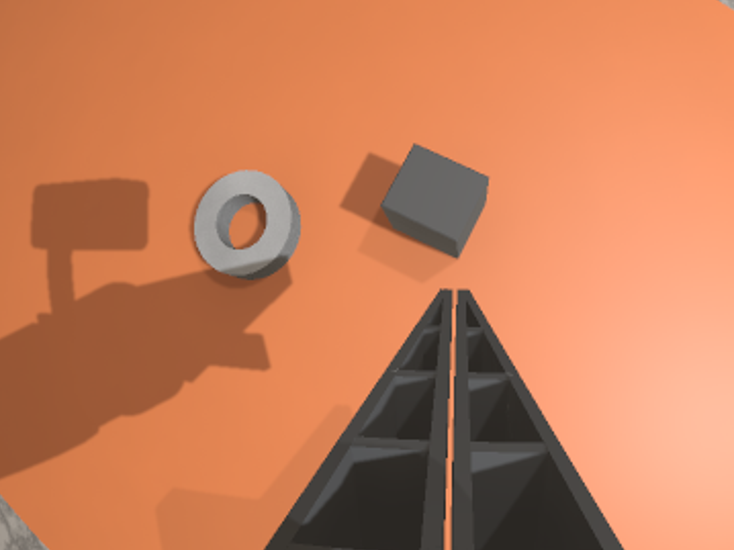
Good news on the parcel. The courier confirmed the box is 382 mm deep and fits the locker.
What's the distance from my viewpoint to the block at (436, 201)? 254 mm
